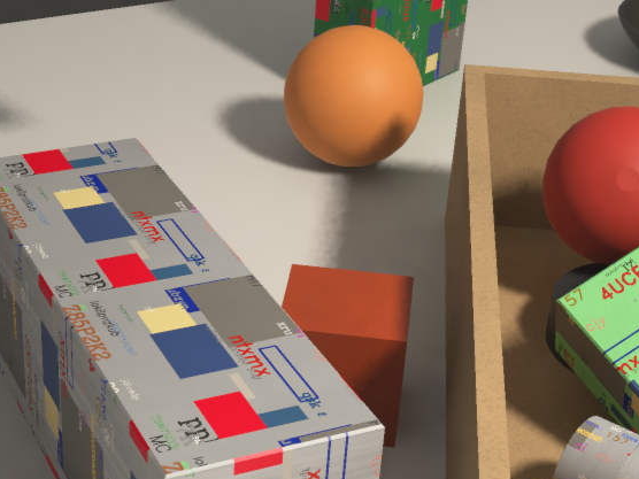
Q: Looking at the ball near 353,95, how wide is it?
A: 0.064 m
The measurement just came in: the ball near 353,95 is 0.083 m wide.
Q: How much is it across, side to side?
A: 0.083 m
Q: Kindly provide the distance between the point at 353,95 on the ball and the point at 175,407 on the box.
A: 0.387 m
